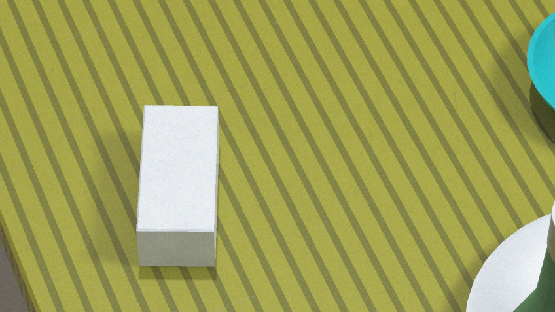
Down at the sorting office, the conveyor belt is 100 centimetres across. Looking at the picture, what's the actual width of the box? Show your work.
Depth ~ 97.5 cm
Edges: (139, 184), (217, 187)
Size in the image = sqrt((217 - 139)**2 + (187 - 184)**2) = 78 px
Focal length ~ 2030 px
Physical size = depth * size in the image / focal length = 97.5 * 78 / 2030 = 3.7 cm
